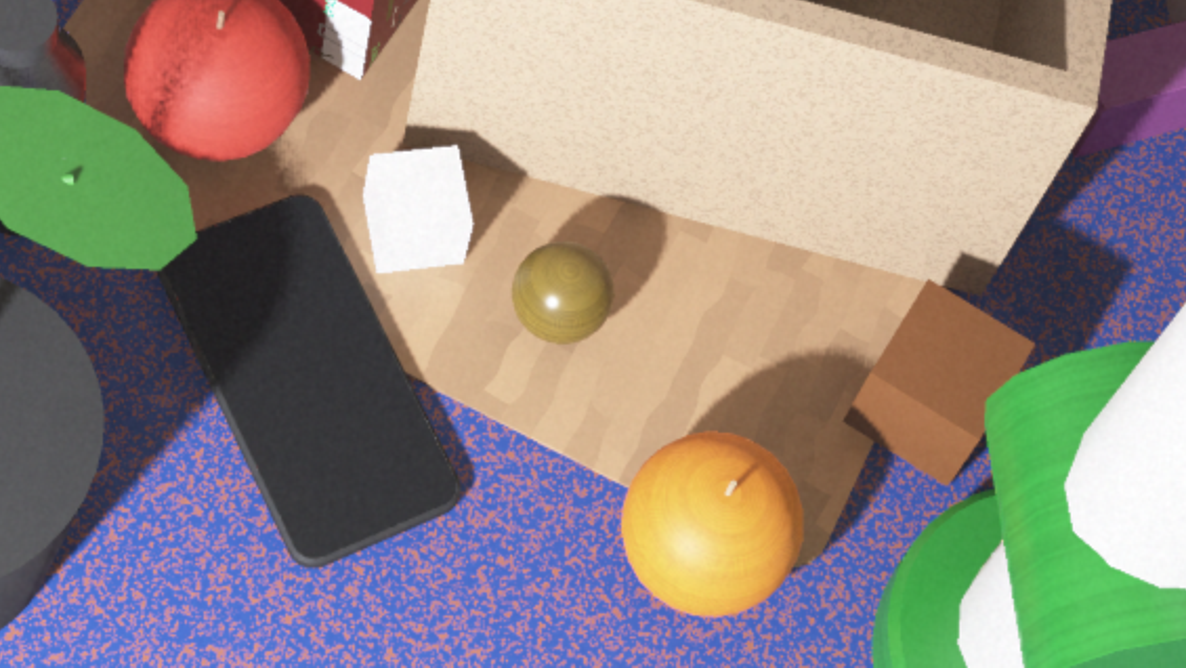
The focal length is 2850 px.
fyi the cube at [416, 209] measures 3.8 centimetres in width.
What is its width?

3.8 centimetres

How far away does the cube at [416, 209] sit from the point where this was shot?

~110.3 centimetres

